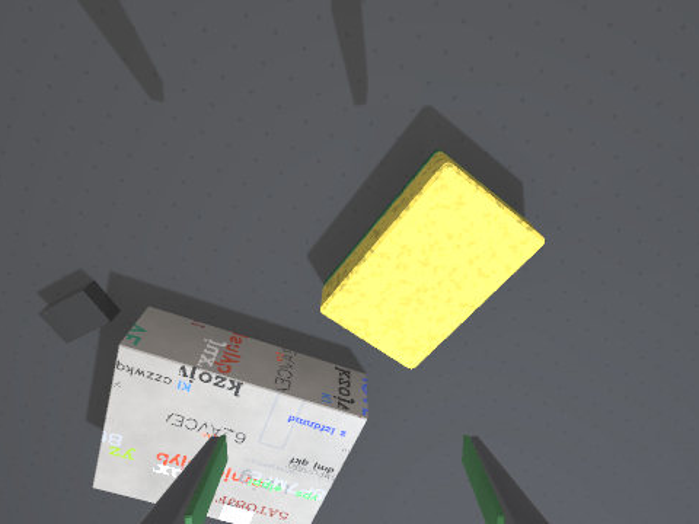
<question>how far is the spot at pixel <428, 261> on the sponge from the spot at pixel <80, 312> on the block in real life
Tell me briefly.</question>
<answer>Around 22 cm, point to point.</answer>
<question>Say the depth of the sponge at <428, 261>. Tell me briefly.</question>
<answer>Depth: 24.4 cm.</answer>
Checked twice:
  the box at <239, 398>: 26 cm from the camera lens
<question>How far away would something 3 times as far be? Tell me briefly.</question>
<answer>Going by the figure you gave, it's 78 cm.</answer>
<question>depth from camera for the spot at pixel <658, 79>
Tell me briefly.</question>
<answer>The depth is 22 cm.</answer>
